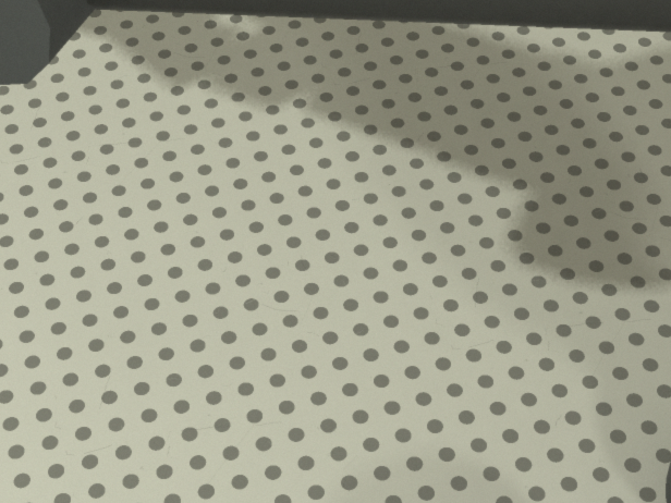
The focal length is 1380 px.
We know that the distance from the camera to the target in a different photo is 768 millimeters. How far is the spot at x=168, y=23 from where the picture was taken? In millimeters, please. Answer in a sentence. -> The camera is 863 millimeters from the spot at x=168, y=23.
